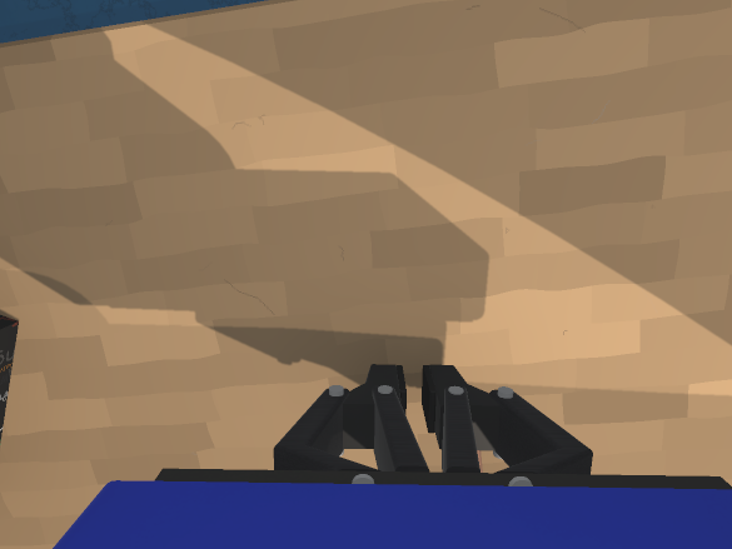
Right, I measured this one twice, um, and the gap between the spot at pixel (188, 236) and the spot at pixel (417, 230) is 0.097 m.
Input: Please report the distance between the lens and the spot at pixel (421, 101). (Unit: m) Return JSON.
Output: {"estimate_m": 0.168}
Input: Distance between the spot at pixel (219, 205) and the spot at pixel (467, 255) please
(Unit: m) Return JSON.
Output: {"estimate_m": 0.105}
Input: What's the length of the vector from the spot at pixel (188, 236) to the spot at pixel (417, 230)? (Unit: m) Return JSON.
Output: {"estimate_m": 0.097}
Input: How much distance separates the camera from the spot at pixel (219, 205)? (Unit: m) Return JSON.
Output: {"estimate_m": 0.182}
